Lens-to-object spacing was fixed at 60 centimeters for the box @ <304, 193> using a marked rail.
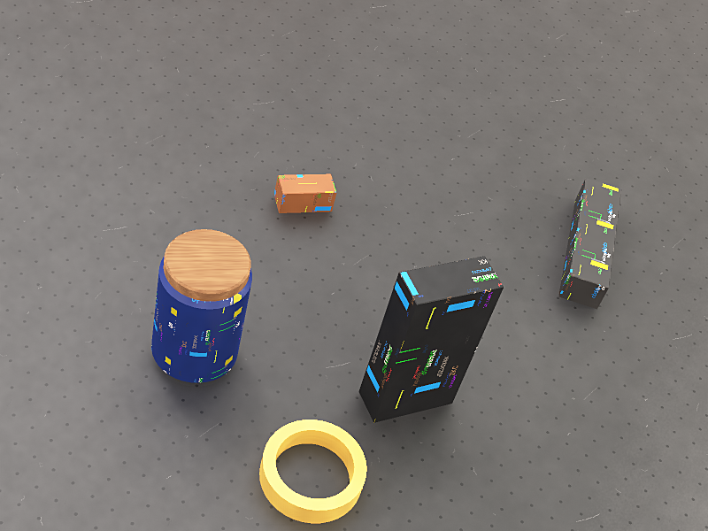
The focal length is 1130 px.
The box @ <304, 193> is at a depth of 60 centimeters.
